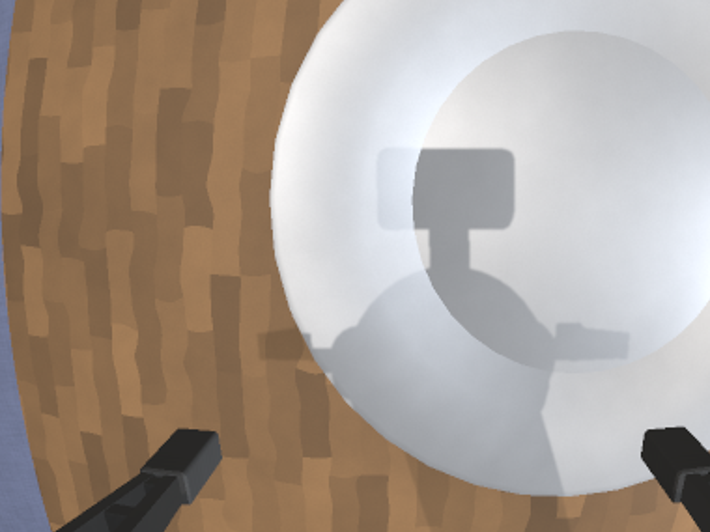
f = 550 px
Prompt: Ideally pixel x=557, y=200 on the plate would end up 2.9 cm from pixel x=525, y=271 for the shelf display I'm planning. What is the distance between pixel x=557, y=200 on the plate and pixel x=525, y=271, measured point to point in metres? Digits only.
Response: 0.032

